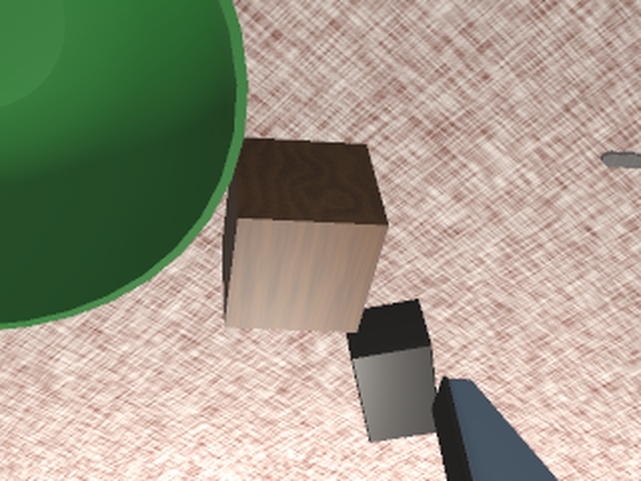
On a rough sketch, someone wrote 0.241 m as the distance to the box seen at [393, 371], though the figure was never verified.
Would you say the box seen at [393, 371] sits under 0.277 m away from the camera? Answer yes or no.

no

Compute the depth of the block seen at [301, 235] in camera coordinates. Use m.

0.249 m

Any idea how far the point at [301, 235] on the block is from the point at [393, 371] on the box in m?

0.11 m

